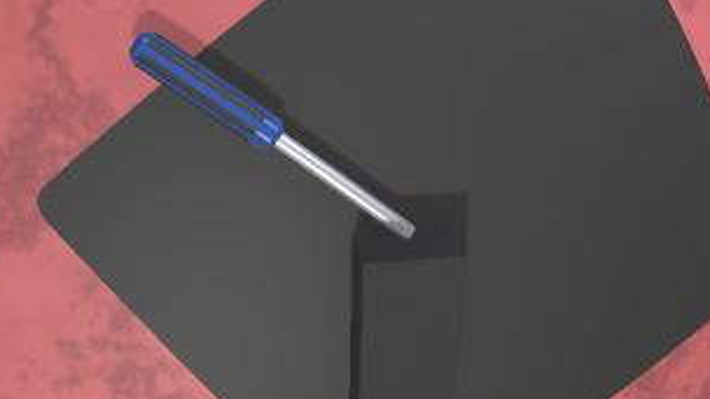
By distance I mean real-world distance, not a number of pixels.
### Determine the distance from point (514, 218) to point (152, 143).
17.5cm

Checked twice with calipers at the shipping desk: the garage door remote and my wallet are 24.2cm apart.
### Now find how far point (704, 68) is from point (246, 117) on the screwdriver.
23.6cm

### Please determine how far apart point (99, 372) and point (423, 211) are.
18.3cm

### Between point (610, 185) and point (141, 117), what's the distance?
23.1cm

